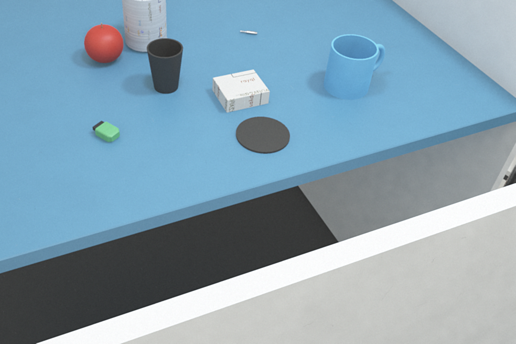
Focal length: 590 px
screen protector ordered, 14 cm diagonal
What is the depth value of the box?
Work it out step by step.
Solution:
Physical size ≈ 9.0 cm
Edge pixels: (216, 95), (264, 85)
Size in the image = √((264 − 216)² + (95 − 85)²) = 49 px
Depth = focal length × physical size / size in the image = 590 × 9.0 / 49 = 108.4 cm
